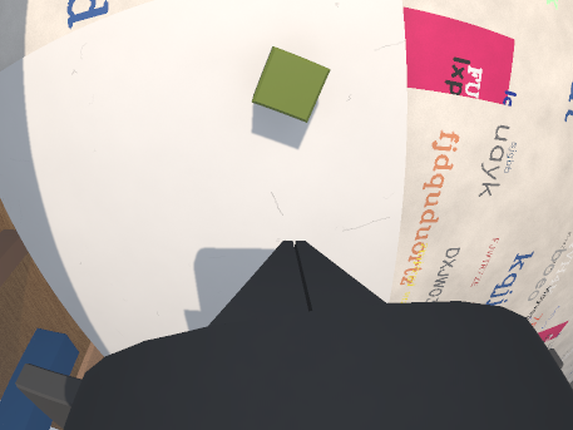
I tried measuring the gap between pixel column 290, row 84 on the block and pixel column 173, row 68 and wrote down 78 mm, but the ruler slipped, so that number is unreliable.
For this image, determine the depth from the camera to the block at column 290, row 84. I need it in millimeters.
Roughly 112 mm from the viewpoint.

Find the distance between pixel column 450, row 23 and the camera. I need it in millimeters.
Around 120 mm.

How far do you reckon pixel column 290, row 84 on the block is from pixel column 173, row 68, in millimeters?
Approximately 60 mm.

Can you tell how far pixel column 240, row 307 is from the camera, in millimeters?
Around 61 mm.

